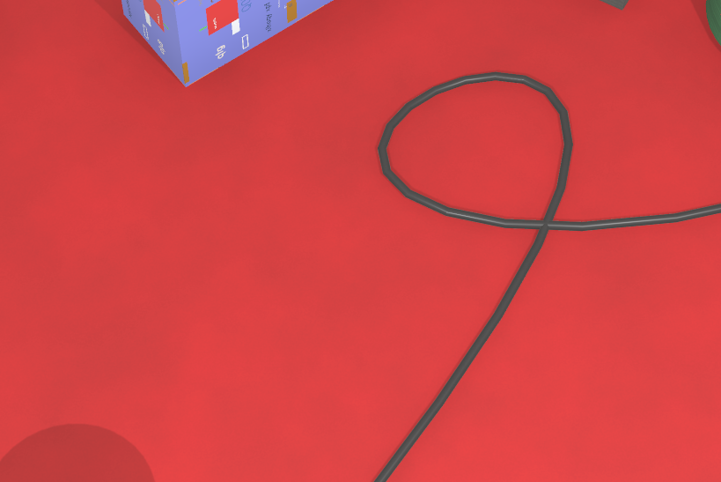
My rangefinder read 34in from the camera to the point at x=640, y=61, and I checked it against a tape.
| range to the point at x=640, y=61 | 34in |
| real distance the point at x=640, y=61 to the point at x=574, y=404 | 7.3in |
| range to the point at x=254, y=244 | 32in |
